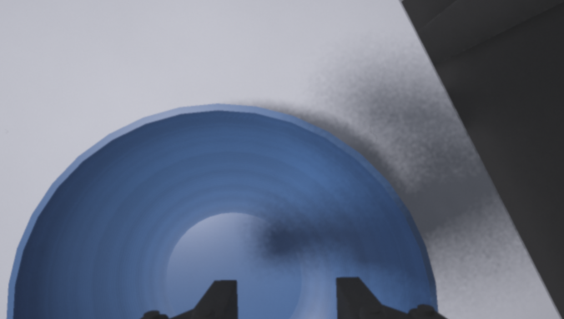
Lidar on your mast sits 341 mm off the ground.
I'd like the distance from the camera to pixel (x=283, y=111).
201 mm
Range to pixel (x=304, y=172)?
184 mm
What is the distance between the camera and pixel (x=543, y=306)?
208 mm
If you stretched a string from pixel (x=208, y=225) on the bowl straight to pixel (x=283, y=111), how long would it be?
79 mm
